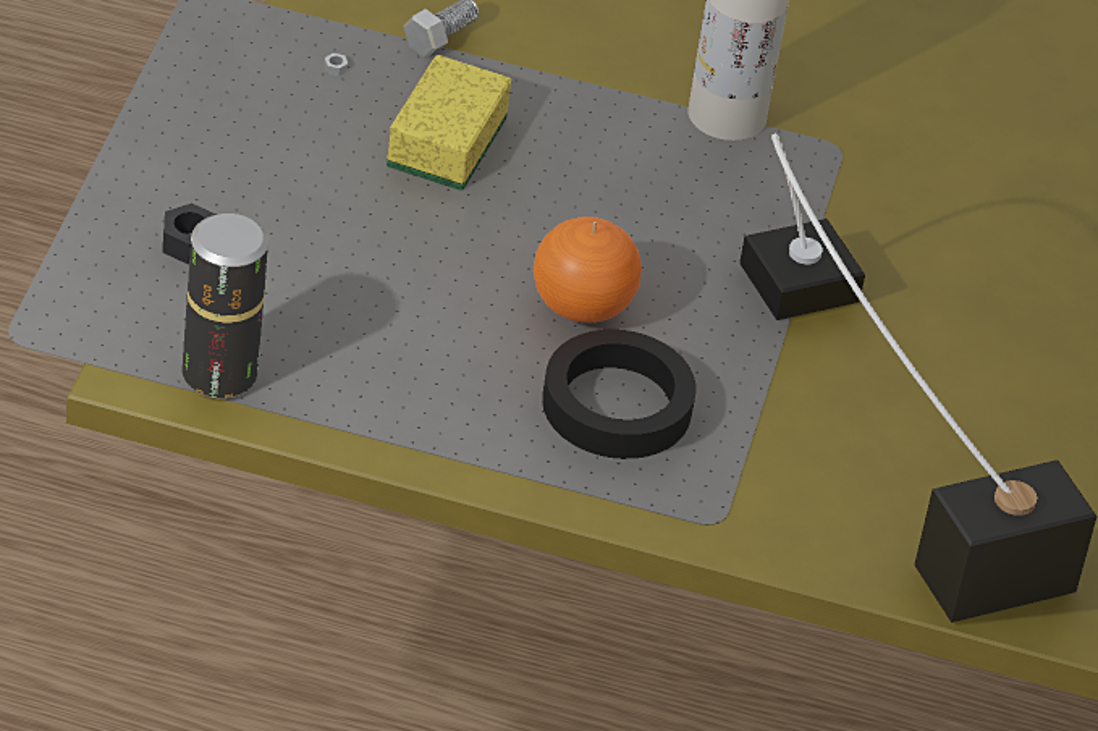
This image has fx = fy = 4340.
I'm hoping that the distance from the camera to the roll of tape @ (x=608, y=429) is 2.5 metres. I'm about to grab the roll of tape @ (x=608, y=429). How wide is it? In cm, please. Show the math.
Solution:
Distance from the camera: about 302.6 cm
Endpoints: (544, 383), (693, 404)
Span in the image = sqrt((693 - 544)^2 + (404 - 383)^2) = 150 px
Real span = distance from the camera * span in the image / focal length = 302.6 * 150 / 4340 = 10.5 cm
